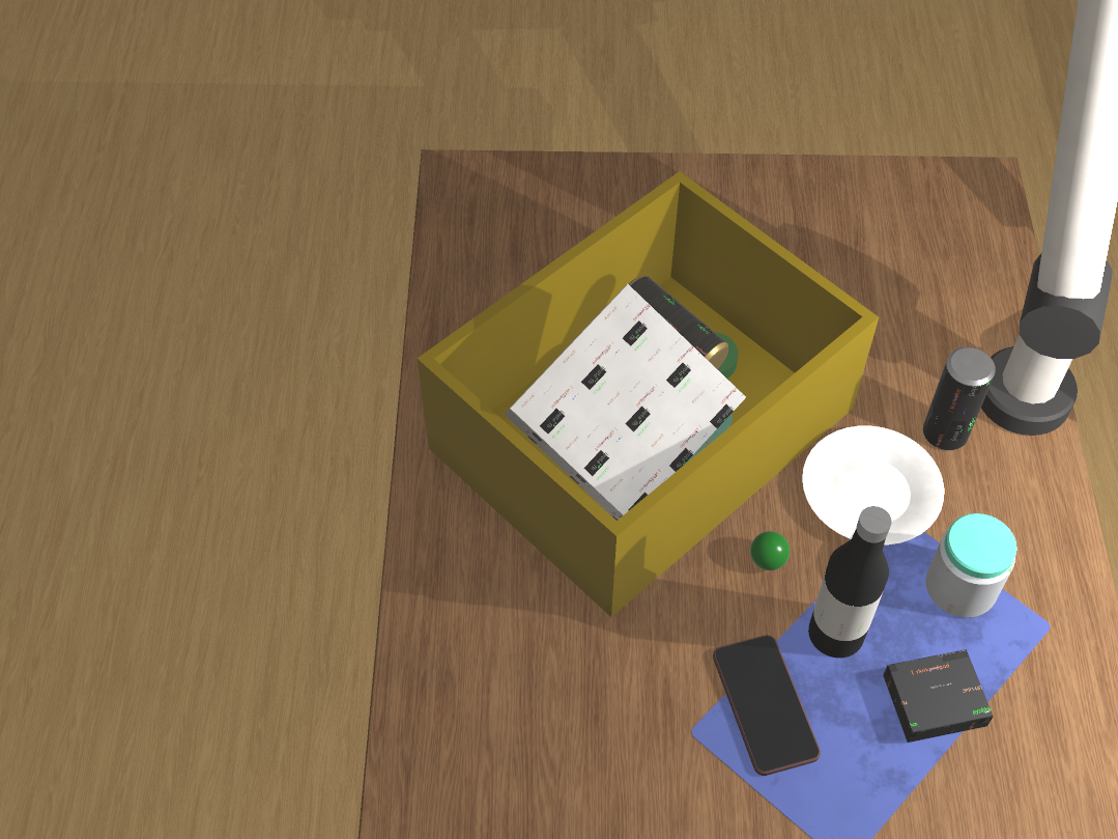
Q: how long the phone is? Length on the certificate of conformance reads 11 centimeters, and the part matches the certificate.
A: 11 centimeters
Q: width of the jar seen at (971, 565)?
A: 6 centimeters
